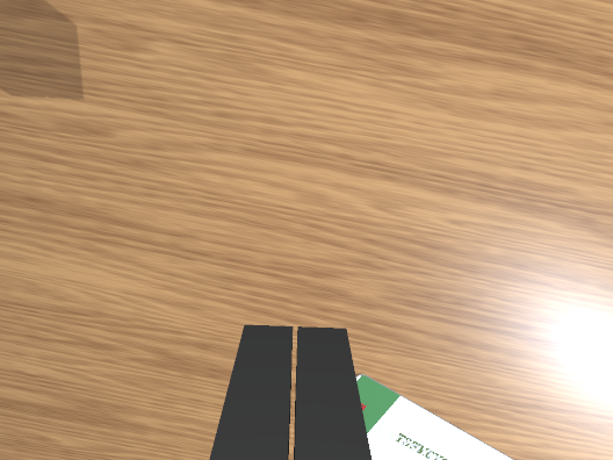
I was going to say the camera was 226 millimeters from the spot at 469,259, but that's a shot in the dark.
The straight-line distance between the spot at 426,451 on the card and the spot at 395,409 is 27 millimeters.
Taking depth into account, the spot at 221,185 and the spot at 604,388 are 175 millimeters apart.
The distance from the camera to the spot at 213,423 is 185 millimeters.
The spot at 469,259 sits 157 millimeters from the camera.
